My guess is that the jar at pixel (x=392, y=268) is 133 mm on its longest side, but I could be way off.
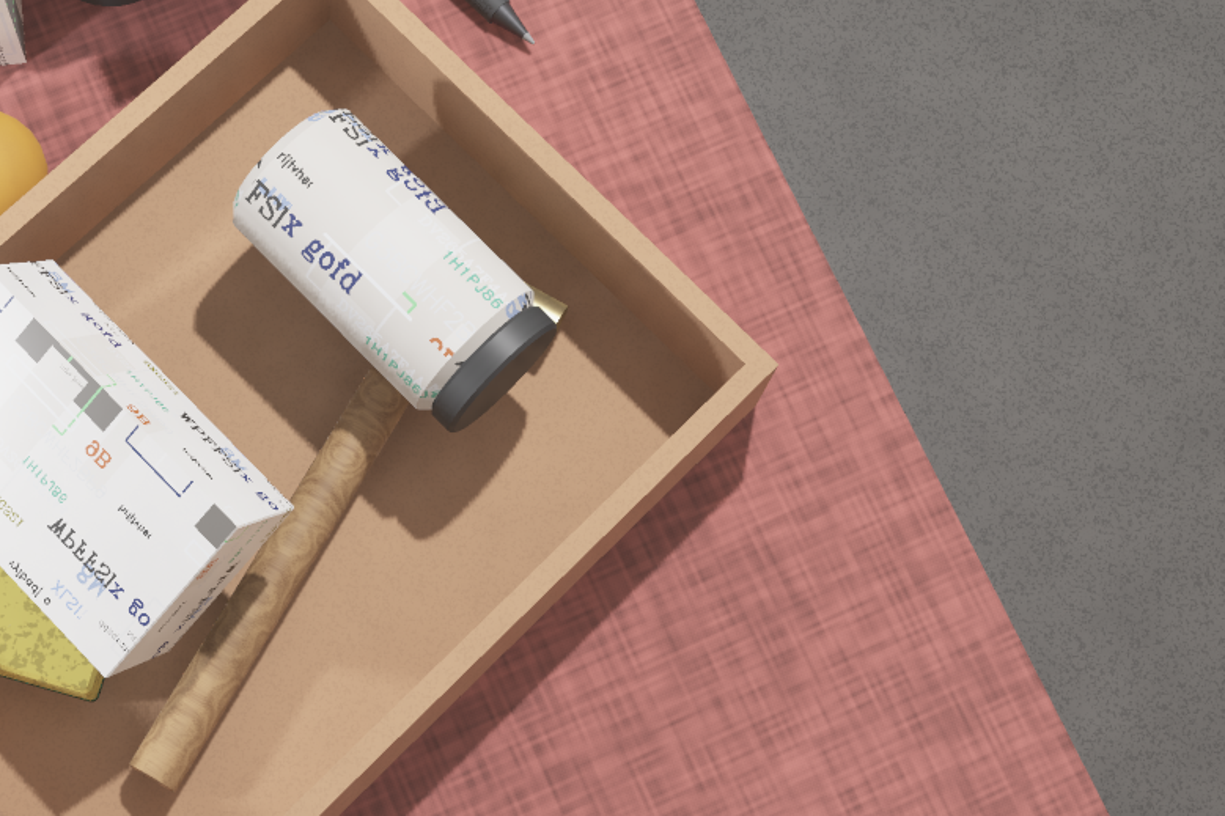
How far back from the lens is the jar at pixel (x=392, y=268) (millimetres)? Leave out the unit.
1165
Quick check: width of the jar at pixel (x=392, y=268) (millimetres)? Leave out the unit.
74
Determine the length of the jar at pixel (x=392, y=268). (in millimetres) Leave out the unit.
155
